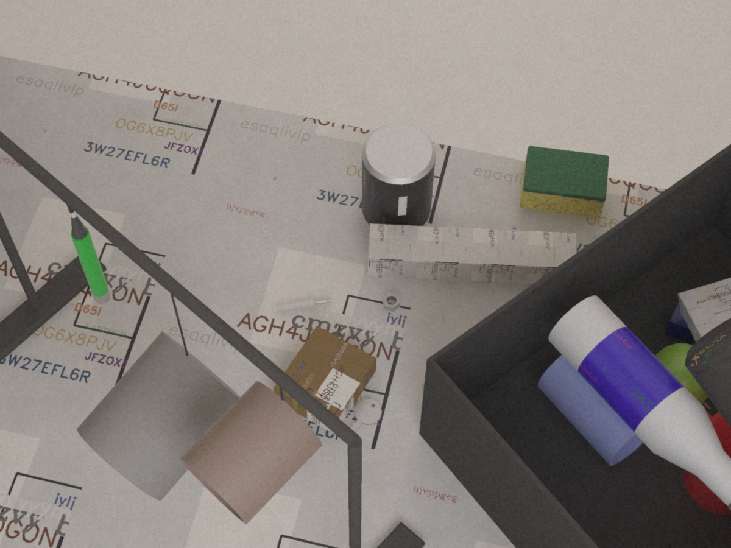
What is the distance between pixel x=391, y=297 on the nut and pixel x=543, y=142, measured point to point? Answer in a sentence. Between pixel x=391, y=297 on the nut and pixel x=543, y=142, the distance is 102.3 centimeters.
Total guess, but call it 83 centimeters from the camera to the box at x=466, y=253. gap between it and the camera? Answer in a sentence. The range from the camera to the box at x=466, y=253 is 137.6 centimeters.
